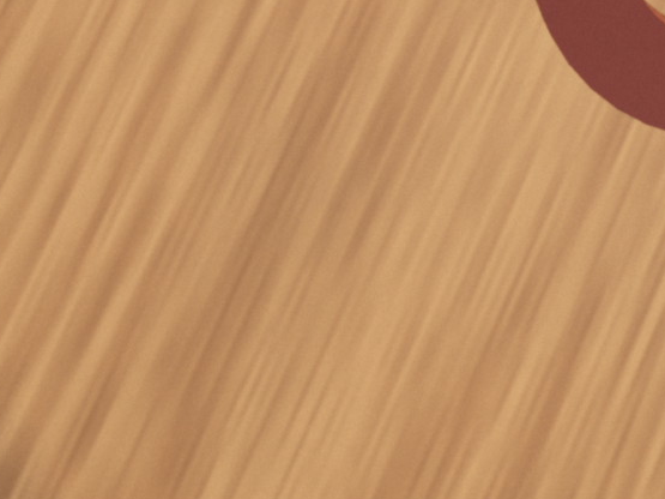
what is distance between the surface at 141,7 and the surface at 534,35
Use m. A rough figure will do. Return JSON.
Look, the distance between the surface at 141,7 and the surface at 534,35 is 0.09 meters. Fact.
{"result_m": 0.09}
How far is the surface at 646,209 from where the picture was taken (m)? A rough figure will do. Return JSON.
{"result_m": 0.68}
